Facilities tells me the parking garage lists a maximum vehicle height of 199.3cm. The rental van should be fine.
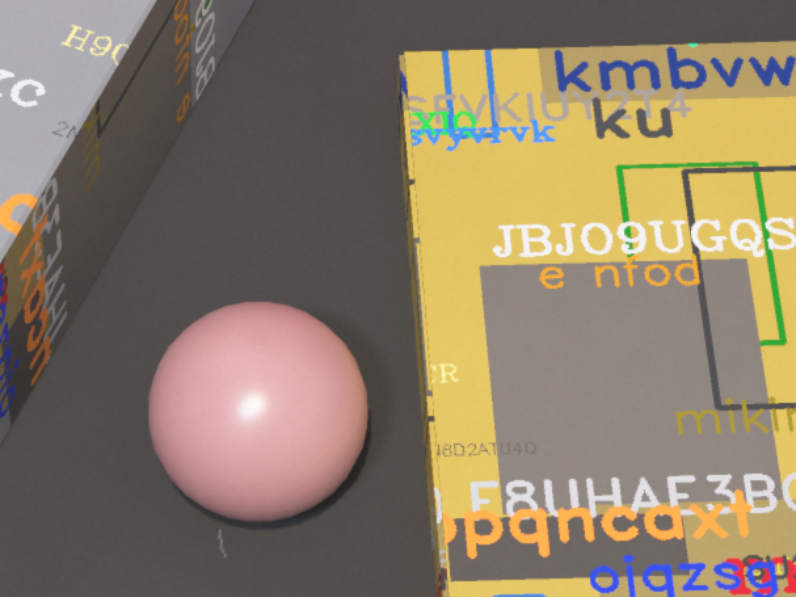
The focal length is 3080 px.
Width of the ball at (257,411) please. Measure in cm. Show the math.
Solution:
Depth: about 54.9 cm
Edges: (180, 489), (334, 335)
Span in the image = sqrt((334 - 180)^2 + (489 - 335)^2) = 218 px
Physical span = depth * span in the image / focal length = 54.9 * 218 / 3080 = 3.9 cm
